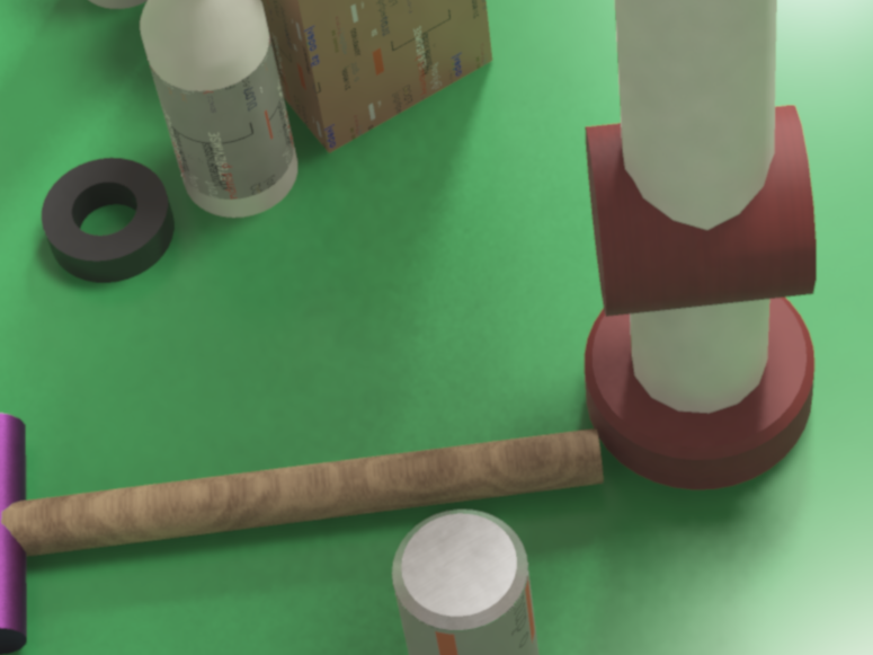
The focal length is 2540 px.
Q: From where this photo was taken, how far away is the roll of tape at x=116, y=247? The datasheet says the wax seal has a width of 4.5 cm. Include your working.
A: True size ≈ 6.1 cm
Opposite edges: (47, 240), (168, 200)
Size in the image = √((168 - 47)² + (240 - 200)²) = 127 px
Depth = focal length × true size / size in the image = 2540 × 6.1 / 127 = 122.0 cm
